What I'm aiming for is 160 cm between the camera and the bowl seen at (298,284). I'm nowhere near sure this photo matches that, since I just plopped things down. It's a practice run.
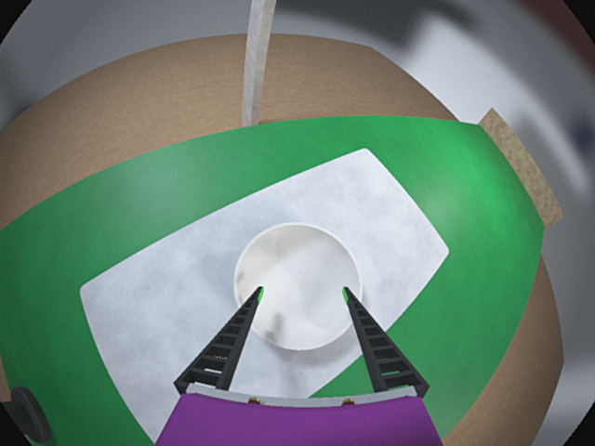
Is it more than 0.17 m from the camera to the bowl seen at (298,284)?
Yes.
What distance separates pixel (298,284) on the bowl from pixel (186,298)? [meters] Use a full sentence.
The distance from pixel (298,284) on the bowl to pixel (186,298) is 0.117 m.
